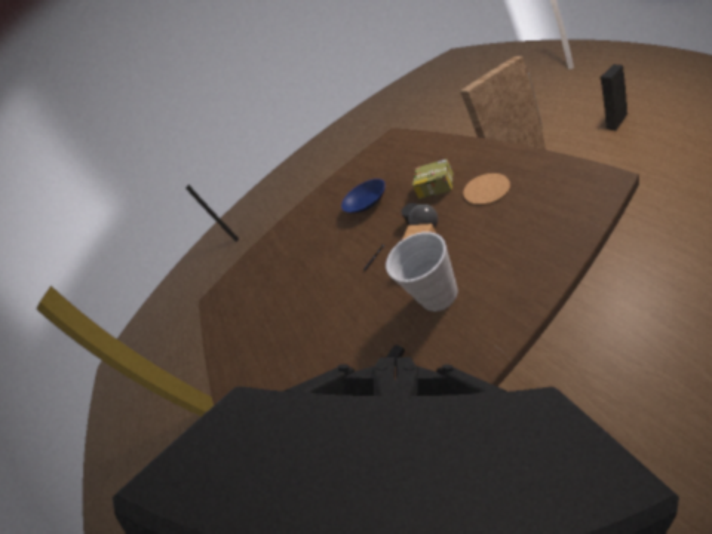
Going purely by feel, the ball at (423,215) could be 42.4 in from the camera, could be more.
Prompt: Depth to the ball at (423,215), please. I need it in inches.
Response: 22 in

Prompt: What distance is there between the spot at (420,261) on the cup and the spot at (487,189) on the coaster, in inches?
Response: 9.4 in

